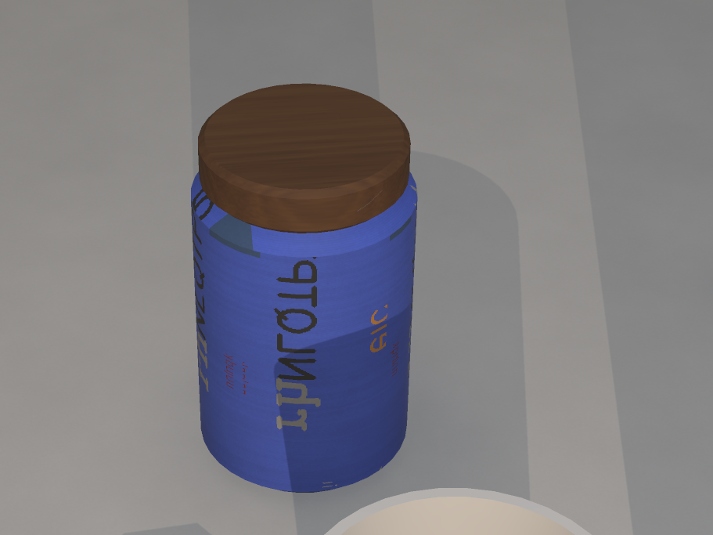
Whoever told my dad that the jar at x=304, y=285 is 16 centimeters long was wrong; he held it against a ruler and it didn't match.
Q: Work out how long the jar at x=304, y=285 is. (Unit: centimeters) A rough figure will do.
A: 13
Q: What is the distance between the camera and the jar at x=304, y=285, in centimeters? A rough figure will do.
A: 52
